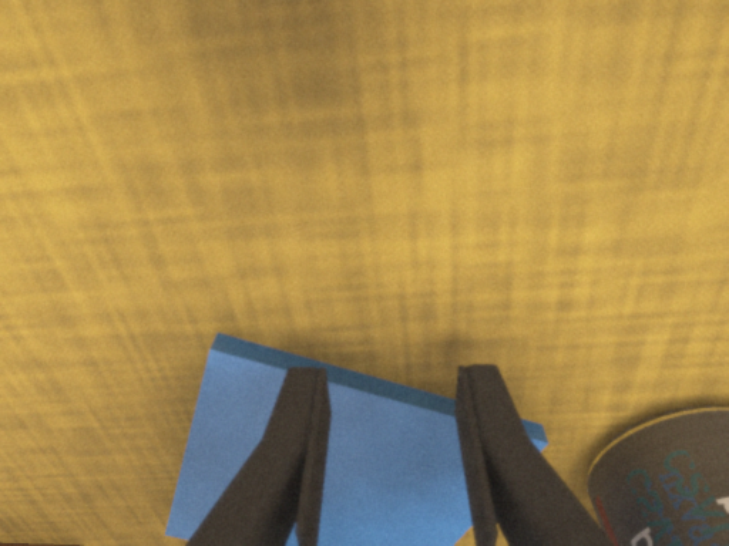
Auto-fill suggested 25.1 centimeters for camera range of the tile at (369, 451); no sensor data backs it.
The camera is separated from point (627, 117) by 8.4 centimeters.
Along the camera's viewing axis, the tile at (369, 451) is 12.9 centimeters out.
